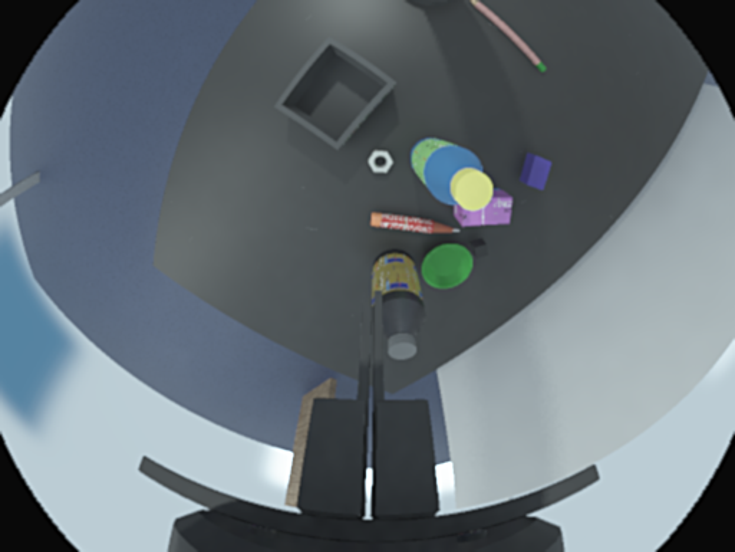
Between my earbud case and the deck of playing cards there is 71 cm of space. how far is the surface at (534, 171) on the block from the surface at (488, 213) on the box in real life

roughly 9.7 cm

